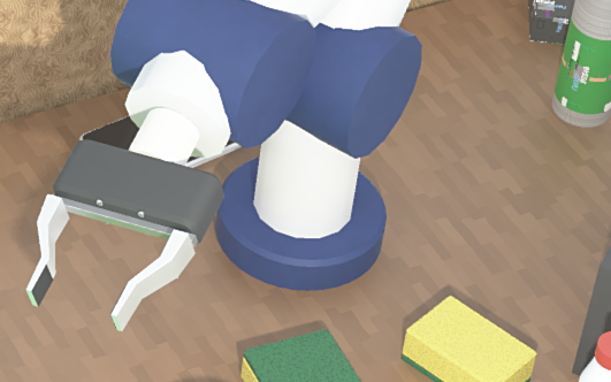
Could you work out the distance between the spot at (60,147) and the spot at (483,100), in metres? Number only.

0.39

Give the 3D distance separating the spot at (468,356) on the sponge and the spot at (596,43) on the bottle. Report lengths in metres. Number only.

0.36

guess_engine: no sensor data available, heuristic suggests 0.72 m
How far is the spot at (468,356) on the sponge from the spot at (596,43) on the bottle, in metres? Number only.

0.36

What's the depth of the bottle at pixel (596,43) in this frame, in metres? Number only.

2.3

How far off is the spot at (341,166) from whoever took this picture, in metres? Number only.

2.13

